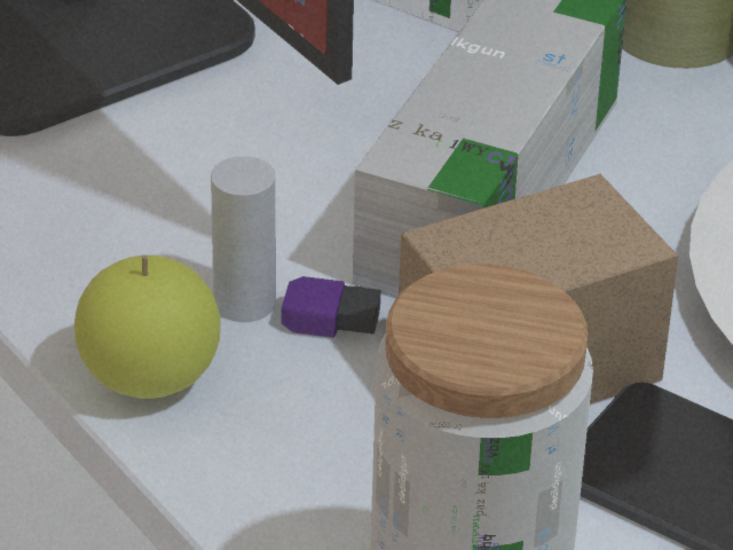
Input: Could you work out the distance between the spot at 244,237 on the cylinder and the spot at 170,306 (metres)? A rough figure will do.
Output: ~0.06 metres
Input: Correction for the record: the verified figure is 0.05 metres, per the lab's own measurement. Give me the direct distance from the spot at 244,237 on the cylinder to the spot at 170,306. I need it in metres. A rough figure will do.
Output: 0.05 metres
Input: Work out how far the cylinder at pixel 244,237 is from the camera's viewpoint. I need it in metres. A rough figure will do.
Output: ~0.91 metres
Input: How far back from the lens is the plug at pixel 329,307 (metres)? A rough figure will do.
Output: ~0.92 metres
